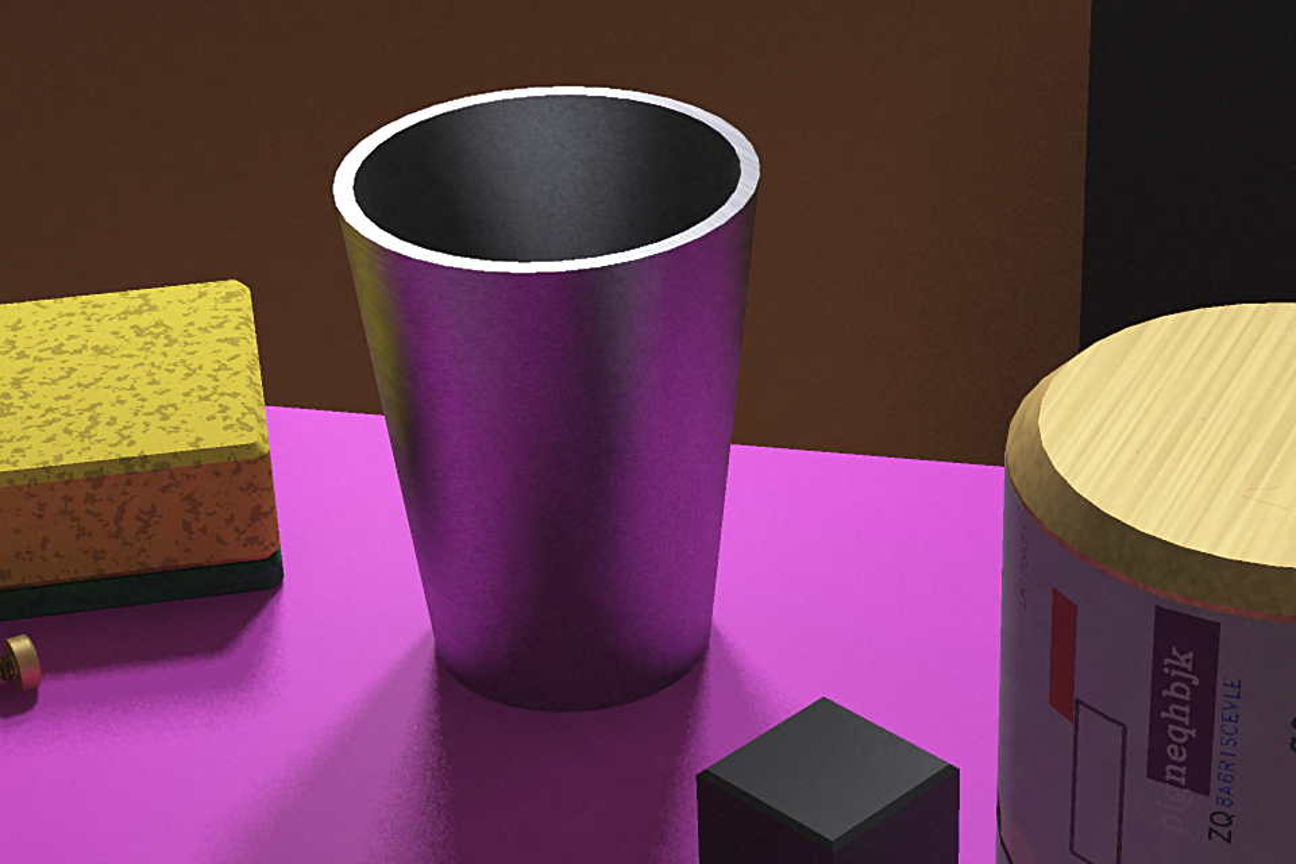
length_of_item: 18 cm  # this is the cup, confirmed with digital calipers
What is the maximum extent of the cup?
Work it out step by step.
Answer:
True size ≈ 18.0 cm, as given
Answer: 18.0 cm
